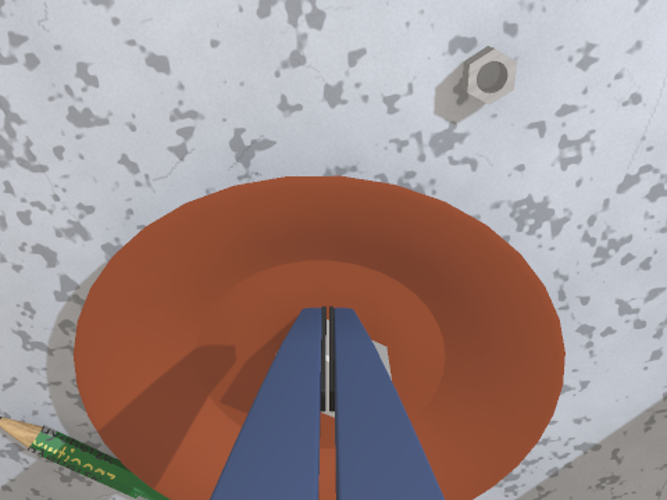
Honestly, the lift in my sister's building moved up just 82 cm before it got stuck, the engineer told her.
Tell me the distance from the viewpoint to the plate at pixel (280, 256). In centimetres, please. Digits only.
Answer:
15.8
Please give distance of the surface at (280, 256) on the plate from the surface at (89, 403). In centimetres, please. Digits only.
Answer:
8.9
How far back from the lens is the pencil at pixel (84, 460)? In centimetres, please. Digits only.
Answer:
20.5
